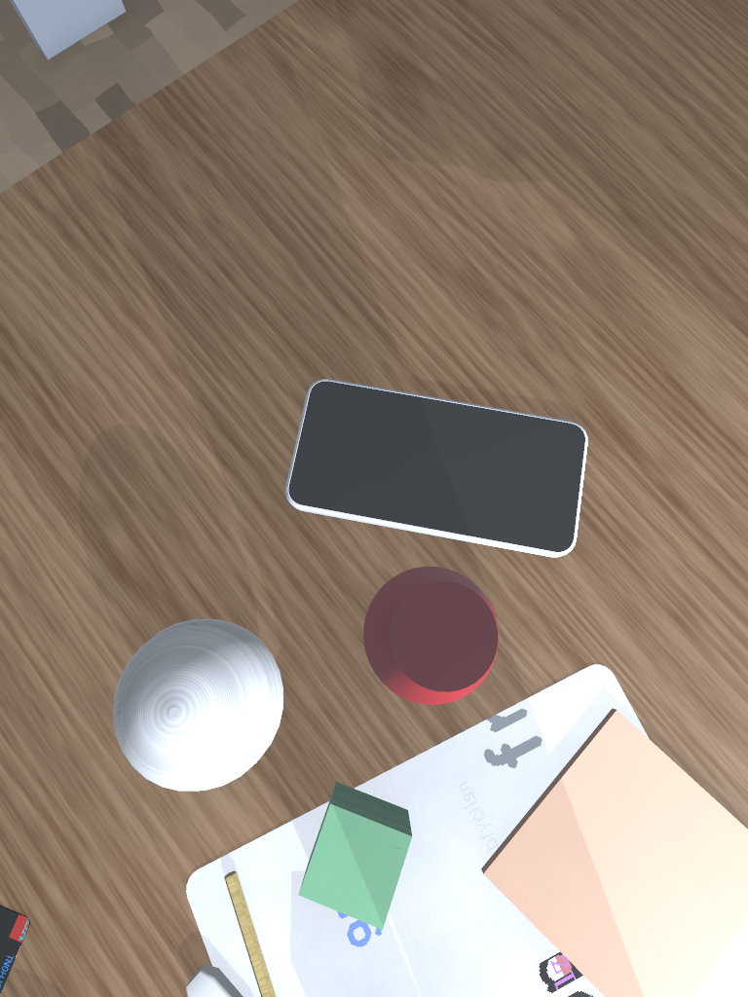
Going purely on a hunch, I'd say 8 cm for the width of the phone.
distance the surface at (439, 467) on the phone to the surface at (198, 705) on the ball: 16 cm
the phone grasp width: 7 cm
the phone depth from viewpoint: 31 cm
